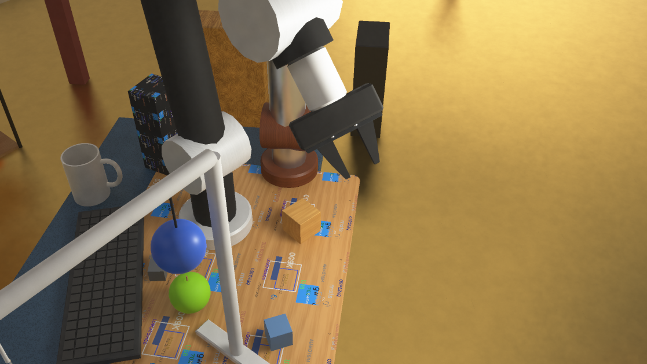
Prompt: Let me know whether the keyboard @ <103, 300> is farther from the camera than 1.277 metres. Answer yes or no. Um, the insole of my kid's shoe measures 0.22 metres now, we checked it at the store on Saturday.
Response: No.

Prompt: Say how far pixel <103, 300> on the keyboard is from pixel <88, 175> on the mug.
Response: 0.279 metres.

